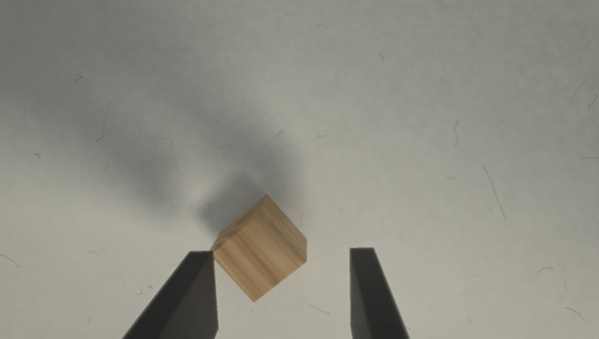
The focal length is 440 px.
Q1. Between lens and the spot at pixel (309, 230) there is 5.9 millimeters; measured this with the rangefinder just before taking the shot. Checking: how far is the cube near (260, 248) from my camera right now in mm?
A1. approx. 154 millimeters

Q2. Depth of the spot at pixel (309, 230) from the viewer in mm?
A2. About 178 millimeters, going by the photo. Is 5.9 millimeters a typo?

